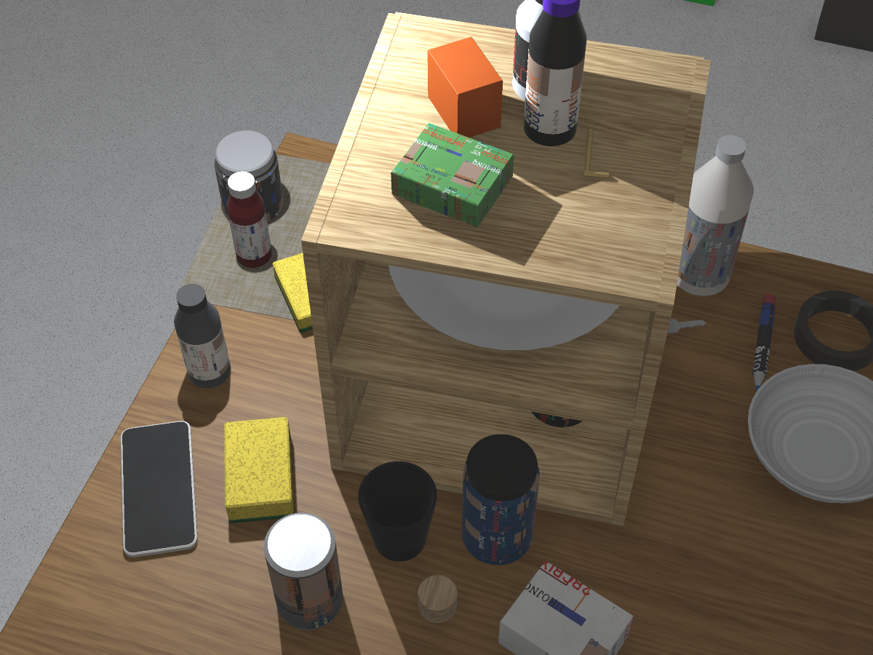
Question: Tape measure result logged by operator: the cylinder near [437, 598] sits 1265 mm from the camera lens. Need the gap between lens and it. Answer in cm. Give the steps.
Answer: Depth = 126.5 cm, as given
There's nothing to calculate: the depth is 126.5 cm.
